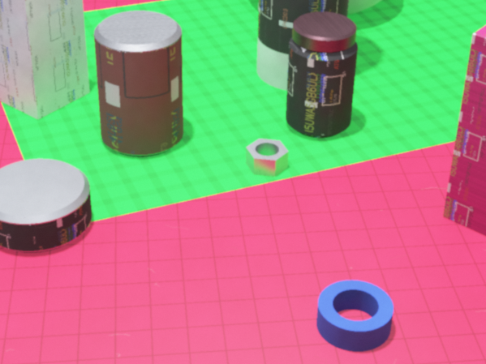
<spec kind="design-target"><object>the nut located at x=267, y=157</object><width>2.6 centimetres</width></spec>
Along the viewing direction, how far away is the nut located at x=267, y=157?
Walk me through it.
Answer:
Actual size ≈ 3.5 cm
Endpoints: (246, 156), (287, 158)
Apparent size = sqrt((287 - 246)^2 + (158 - 156)^2) = 41 px
Focal length ≈ 970 px
Depth = focal length * actual size / apparent size = 970 * 3.5 / 41 = 82.8 cm
